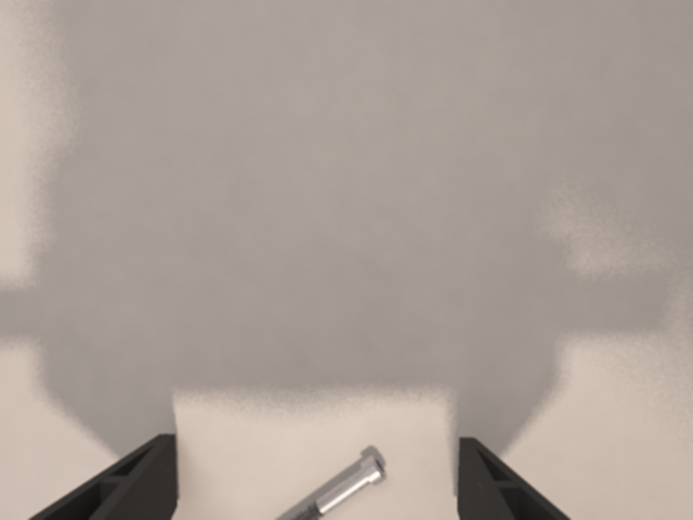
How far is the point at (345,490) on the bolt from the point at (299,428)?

13 mm

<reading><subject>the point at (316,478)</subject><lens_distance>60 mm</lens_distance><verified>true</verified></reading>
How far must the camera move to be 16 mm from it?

44 mm

